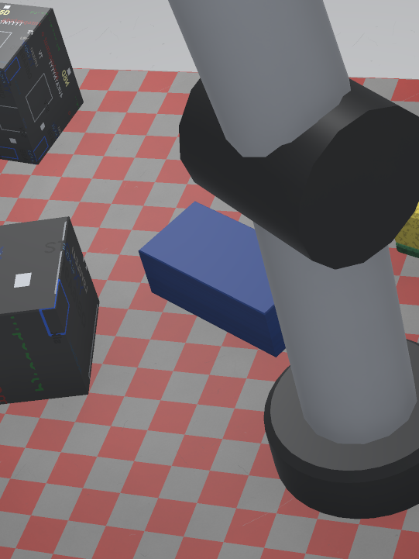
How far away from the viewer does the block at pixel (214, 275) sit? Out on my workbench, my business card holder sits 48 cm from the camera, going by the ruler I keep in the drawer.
92.5 cm
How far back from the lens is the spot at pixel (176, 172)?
104.6 cm
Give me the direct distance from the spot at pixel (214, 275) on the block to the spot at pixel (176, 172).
13.8 cm
